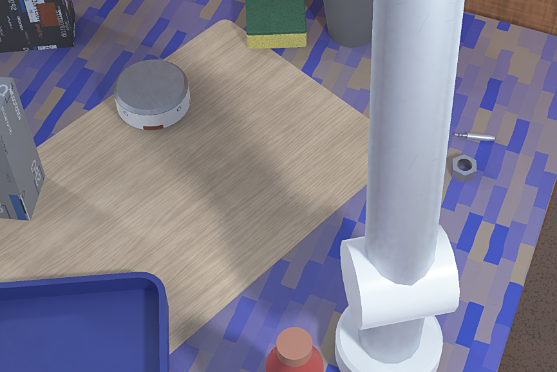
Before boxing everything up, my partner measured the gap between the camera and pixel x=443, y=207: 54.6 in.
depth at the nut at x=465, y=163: 56 in
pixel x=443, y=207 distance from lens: 54.6 in
